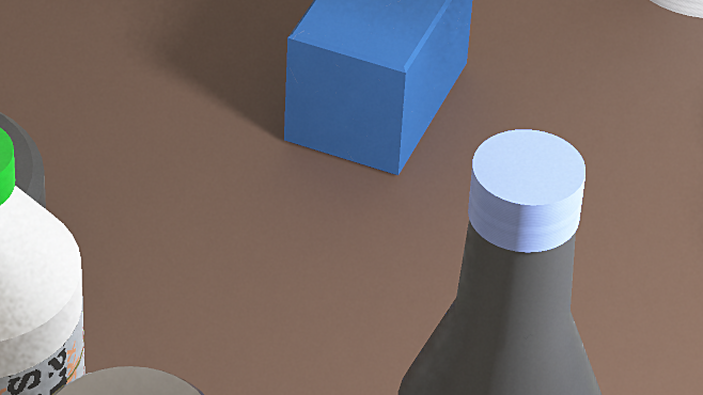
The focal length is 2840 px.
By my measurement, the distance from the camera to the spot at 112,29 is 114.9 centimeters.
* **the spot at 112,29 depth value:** 114.9 centimeters
